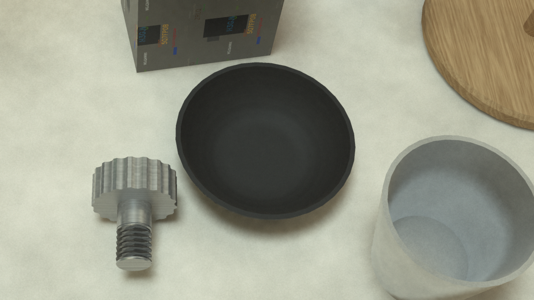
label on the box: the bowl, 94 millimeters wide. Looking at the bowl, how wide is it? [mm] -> 94 mm
